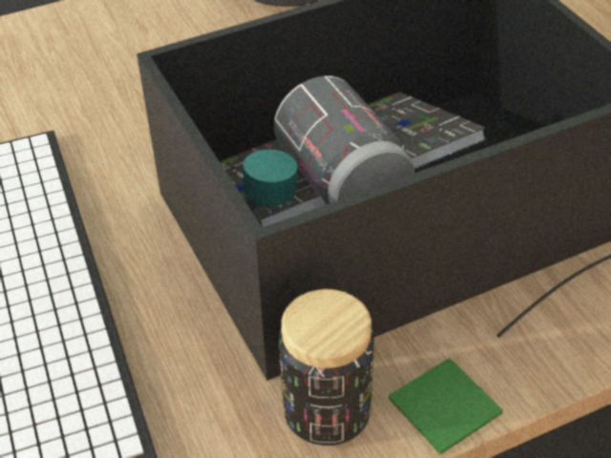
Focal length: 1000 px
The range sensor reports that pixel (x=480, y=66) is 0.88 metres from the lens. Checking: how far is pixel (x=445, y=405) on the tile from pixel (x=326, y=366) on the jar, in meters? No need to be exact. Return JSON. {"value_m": 0.12}
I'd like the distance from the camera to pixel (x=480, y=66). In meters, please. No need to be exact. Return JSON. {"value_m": 0.88}
